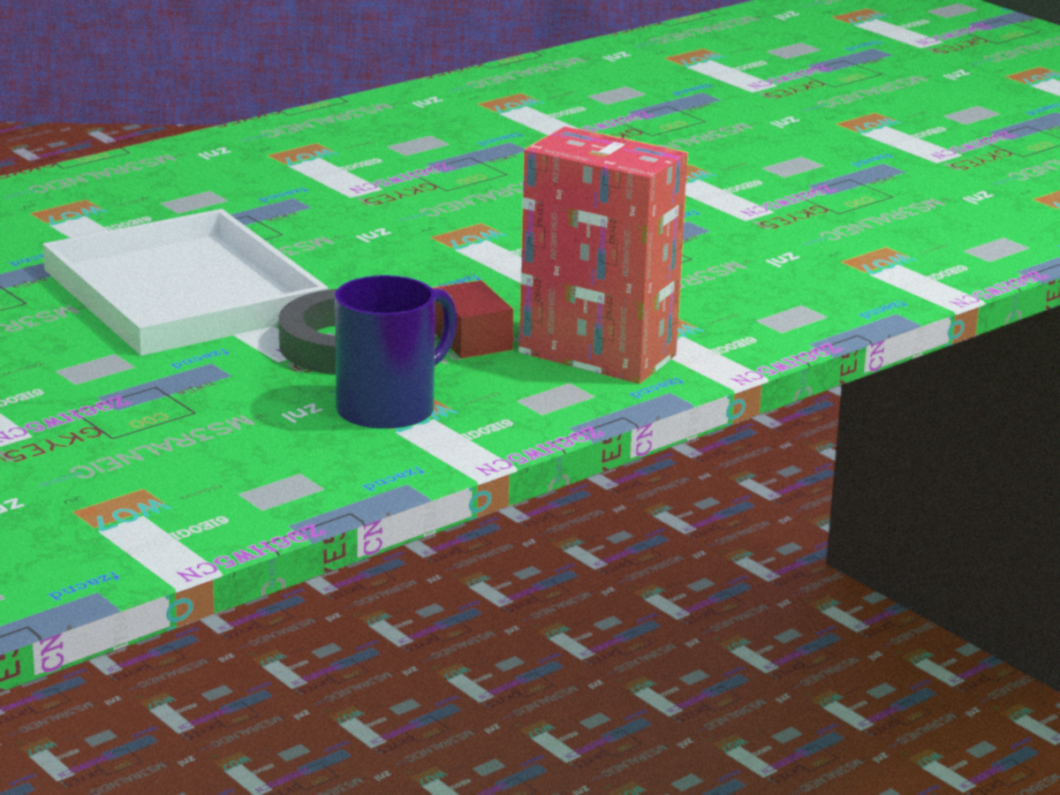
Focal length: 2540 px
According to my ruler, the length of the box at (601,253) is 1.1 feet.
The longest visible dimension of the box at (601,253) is 1.1 feet.
